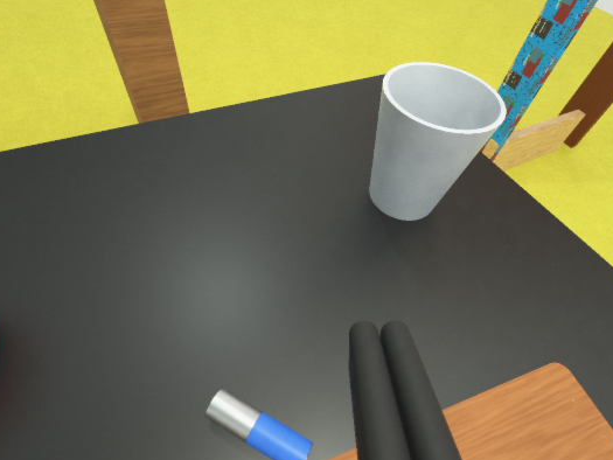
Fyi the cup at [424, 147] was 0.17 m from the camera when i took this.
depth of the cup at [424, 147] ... 0.17 m
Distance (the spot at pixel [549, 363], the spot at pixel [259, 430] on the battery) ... 0.148 m
